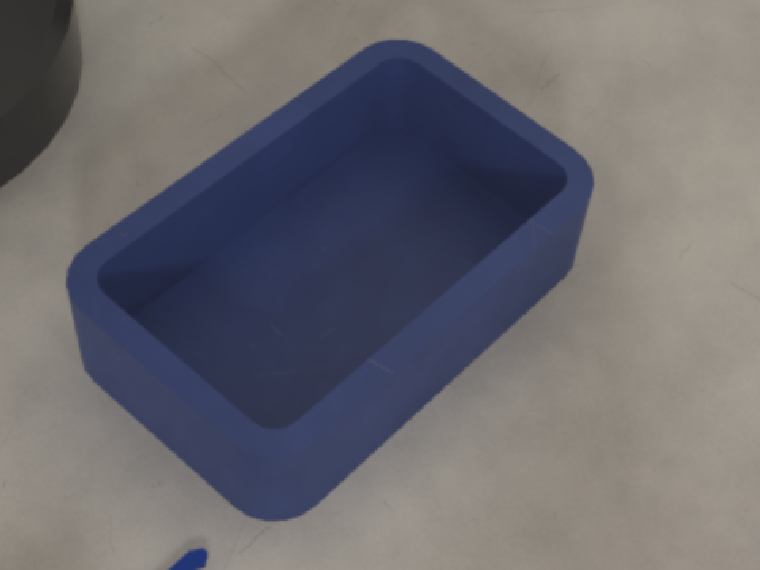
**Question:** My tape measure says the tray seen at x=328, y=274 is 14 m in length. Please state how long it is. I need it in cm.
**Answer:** Roughly 14.3 cm. The 14 m figure must have the wrong number or unit.

